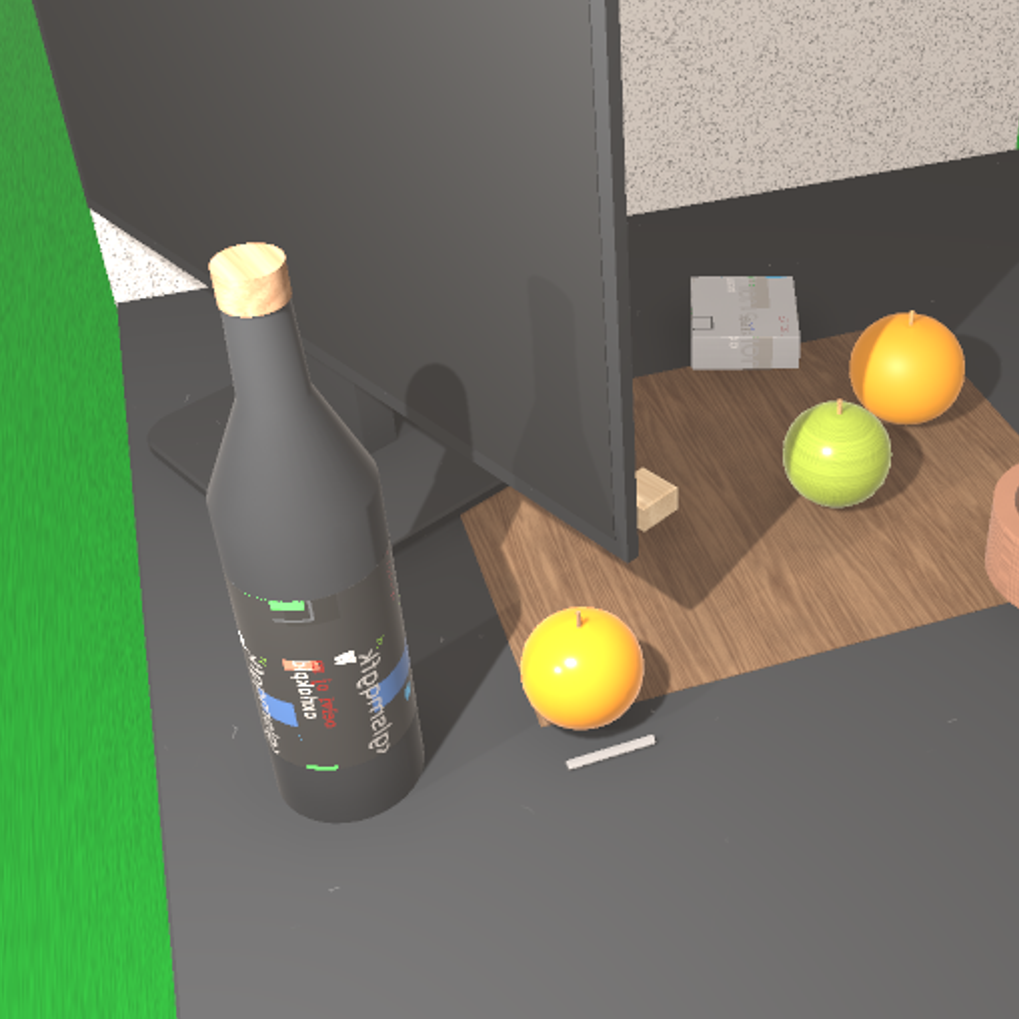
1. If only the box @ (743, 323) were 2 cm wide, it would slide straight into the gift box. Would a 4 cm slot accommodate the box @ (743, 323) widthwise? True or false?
False
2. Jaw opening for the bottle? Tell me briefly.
Probably around 7.3 cm.
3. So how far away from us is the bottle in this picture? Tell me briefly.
66.7 cm from the camera.
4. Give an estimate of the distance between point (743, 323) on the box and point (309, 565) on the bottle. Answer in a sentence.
The distance is about 48.6 cm.
